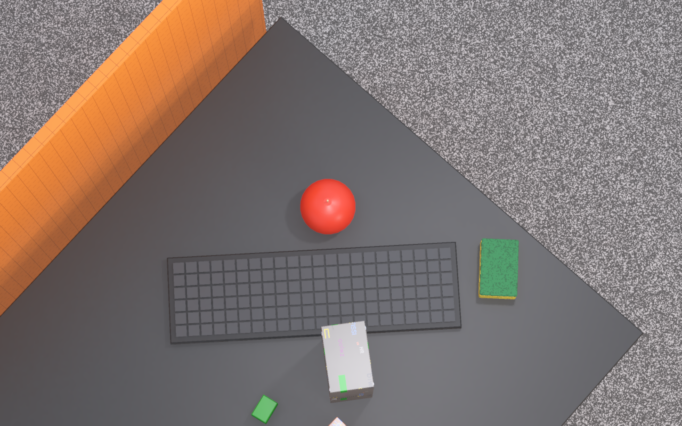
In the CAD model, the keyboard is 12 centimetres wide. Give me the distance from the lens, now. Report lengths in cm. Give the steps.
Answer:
Actual size = 12.0 cm (from the question)
Endpoints: (311, 250), (316, 336)
Apparent size = √((316 - 311)² + (336 - 250)²) = 86 px
Focal length ≈ 1990 px
Depth = focal length × actual size / apparent size = 1990 × 12.0 / 86 = 277.7 cm
